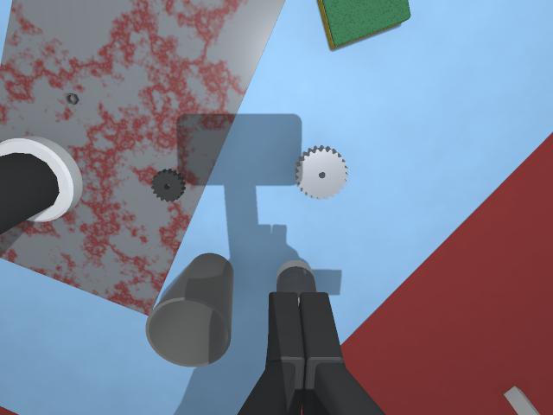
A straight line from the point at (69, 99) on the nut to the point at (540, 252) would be 157.1 centimeters long.
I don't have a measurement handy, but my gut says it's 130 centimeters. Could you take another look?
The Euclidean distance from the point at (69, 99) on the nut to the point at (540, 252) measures 157.1 centimeters.
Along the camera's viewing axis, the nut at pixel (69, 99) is 33.5 centimeters out.
